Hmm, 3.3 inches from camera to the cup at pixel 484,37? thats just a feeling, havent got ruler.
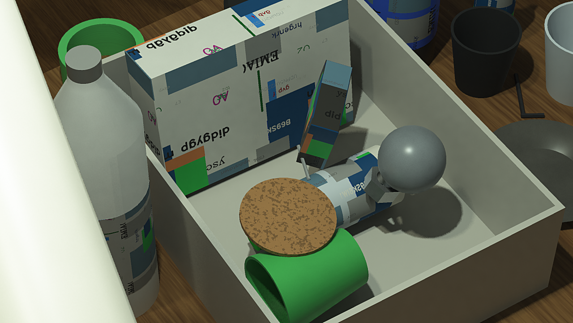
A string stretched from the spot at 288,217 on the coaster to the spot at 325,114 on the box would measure 4.4 inches.
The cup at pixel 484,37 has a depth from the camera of 63.6 inches.
